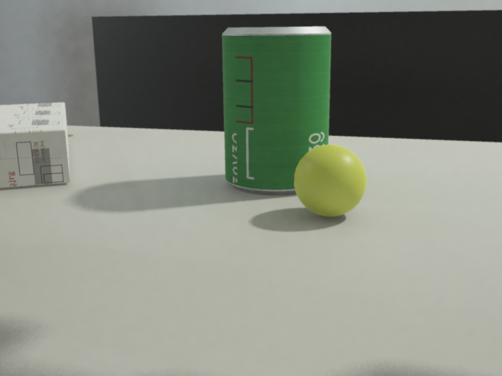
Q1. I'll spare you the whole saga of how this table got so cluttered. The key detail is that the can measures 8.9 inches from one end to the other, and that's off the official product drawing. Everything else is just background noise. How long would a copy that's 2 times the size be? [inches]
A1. 17.8 inches

